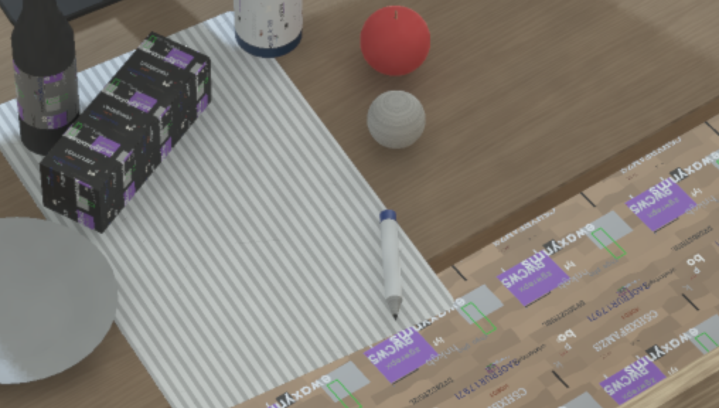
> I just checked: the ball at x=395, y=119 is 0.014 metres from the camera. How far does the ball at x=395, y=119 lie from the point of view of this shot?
That 0.014 metres doesn't fit this picture. I'd estimate 3.46 metres.
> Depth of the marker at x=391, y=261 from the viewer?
roughly 3.39 metres
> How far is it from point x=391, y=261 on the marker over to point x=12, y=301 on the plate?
roughly 0.36 metres
